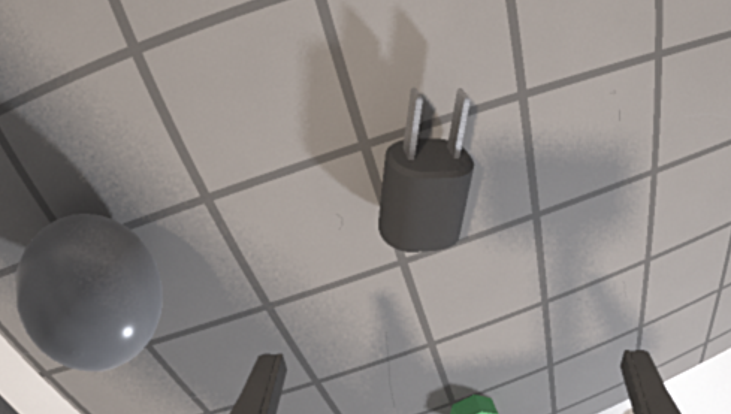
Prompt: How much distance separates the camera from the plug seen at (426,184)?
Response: The range from the camera to the plug seen at (426,184) is 15 centimetres.

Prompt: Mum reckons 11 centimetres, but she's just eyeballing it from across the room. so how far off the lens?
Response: The camera sees the plug seen at (426,184) at a depth of 15 centimetres.

